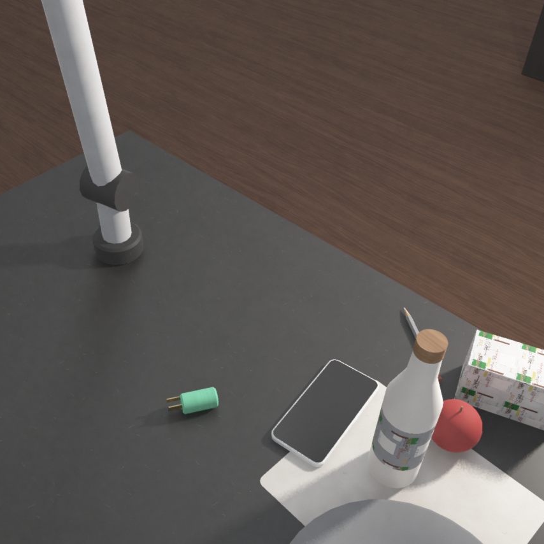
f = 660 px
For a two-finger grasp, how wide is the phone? 0.075 m.
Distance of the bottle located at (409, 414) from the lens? 0.683 m.
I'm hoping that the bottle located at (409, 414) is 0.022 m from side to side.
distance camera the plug 0.844 m.
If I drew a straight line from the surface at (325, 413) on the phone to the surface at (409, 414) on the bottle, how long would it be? 0.178 m.
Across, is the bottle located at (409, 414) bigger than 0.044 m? Yes.
